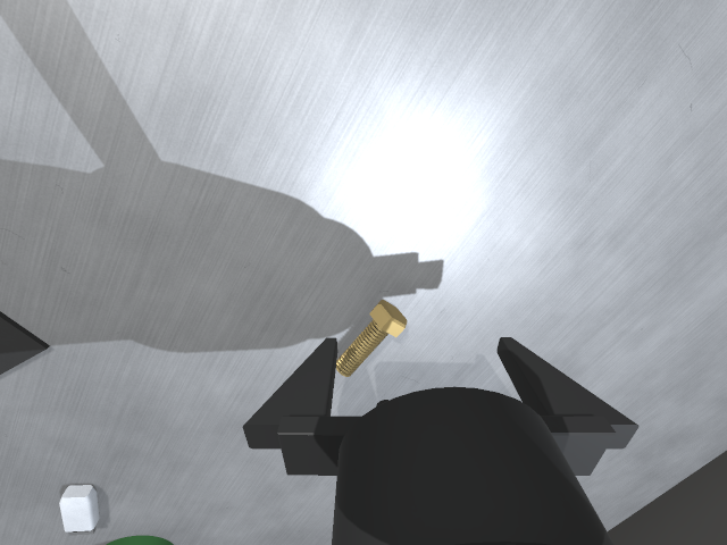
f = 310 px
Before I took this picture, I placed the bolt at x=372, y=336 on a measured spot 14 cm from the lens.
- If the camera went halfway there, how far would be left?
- 7 cm.
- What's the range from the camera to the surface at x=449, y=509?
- 4.6 cm.
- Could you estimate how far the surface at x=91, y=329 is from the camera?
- 12.8 cm.
